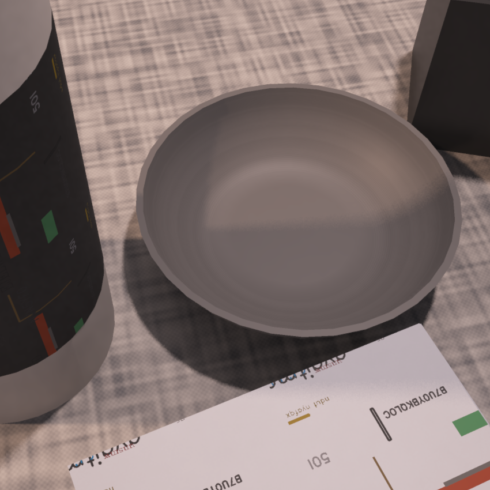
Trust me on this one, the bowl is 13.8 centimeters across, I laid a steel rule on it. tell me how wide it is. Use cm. 13.8 centimeters, as you mentioned.
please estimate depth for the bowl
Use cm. Depth: 35 centimeters.
